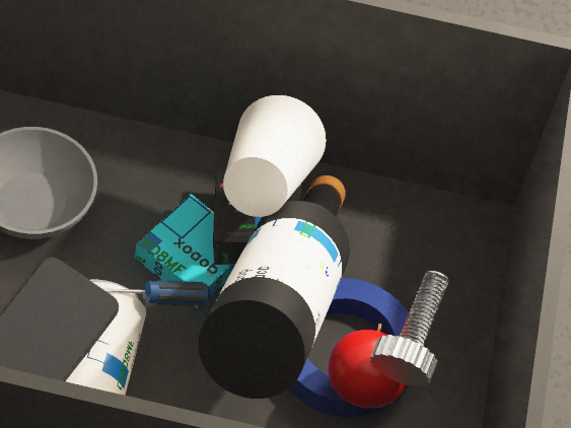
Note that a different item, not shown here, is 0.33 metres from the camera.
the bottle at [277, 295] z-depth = 1.46 metres.
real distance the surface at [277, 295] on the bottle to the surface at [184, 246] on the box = 0.26 metres.
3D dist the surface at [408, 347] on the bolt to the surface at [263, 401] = 0.16 metres.
